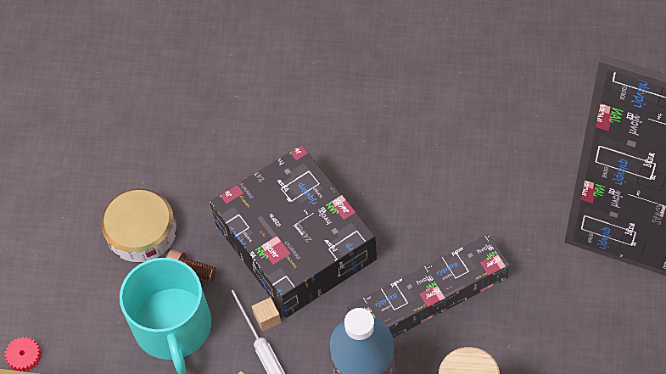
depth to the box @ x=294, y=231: 1.64 m
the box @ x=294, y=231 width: 0.14 m
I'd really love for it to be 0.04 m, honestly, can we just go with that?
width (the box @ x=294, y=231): 0.14 m
